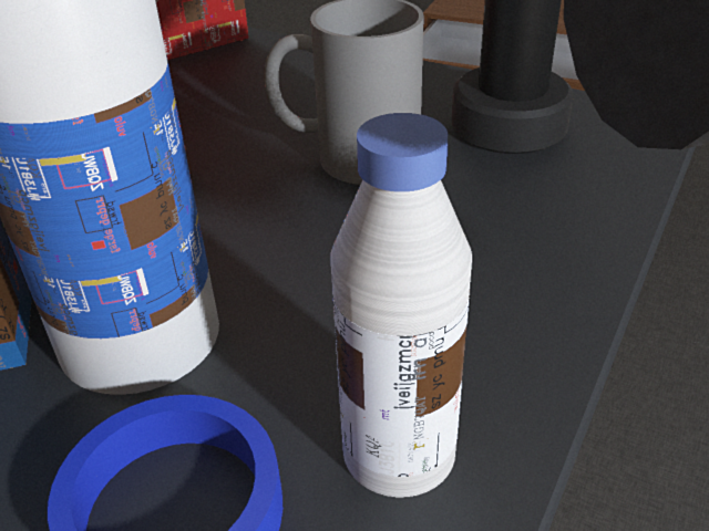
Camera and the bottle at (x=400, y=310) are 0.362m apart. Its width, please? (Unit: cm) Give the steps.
Distance from the camera = 36.2 cm (given)
Opposite edges: (334, 304), (468, 304)
Apparent size = 468 - 334 = 134 px
Focal length ≈ 750 px
True size = distance from the camera * apparent size / focal length = 36.2 * 134 / 750 = 6.5 cm
